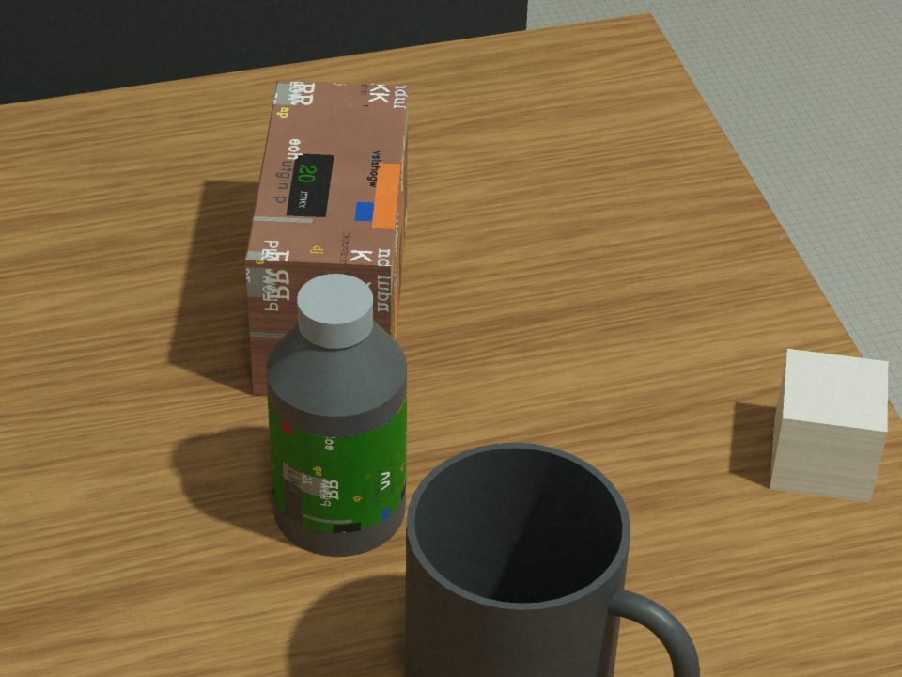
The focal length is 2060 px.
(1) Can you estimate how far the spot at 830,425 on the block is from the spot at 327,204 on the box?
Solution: roughly 24 cm
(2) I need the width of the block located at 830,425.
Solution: roughly 4.7 cm
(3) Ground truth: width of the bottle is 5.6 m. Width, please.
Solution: I think there's been a mix-up: it looks like 5.6 cm, not 5.6 m.
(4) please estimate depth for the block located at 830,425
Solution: roughly 88 cm
